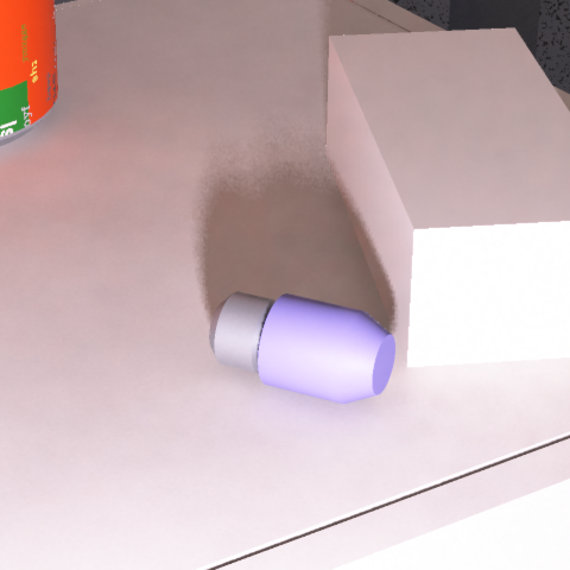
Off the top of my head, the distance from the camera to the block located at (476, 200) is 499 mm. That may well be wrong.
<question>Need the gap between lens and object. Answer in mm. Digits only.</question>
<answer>472</answer>
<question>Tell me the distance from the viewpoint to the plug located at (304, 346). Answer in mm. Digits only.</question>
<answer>452</answer>
